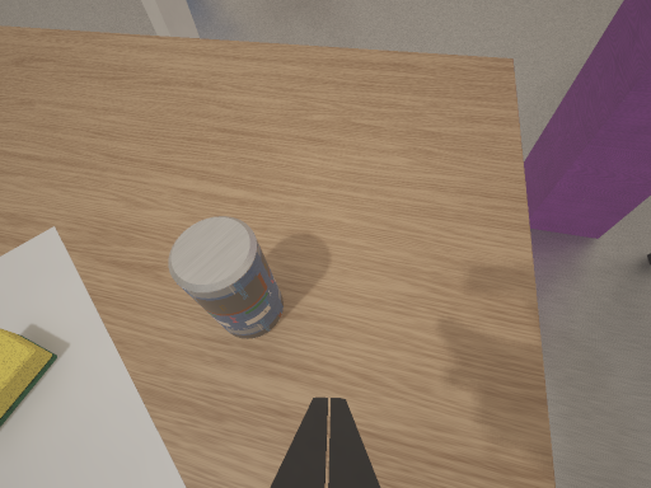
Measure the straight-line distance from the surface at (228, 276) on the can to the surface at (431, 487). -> about 226 millimeters
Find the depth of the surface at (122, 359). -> about 317 millimeters
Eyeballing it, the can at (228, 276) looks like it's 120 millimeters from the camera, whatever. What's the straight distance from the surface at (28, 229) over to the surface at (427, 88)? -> about 614 millimeters
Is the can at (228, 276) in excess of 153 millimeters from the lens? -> yes
